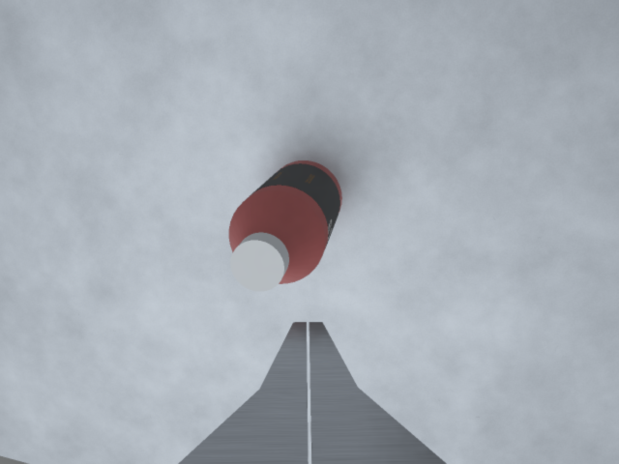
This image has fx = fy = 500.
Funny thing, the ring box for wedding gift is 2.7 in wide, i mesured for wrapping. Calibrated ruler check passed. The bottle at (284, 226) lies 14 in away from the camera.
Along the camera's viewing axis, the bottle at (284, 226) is 14 in out.
